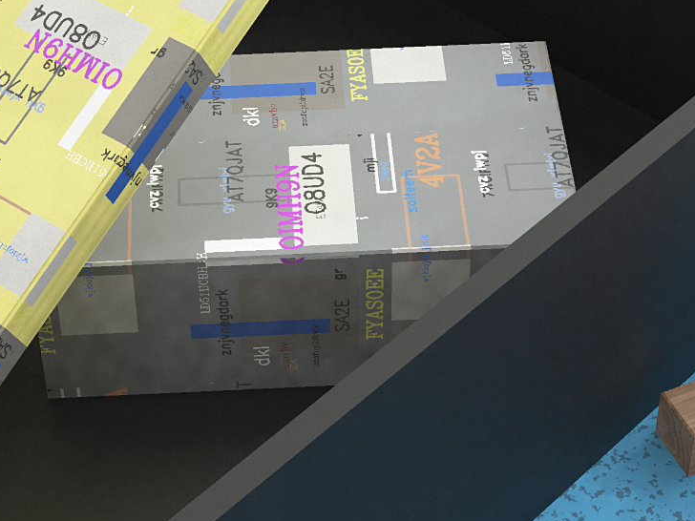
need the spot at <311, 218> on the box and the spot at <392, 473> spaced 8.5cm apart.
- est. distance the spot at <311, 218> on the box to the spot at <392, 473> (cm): 11.9
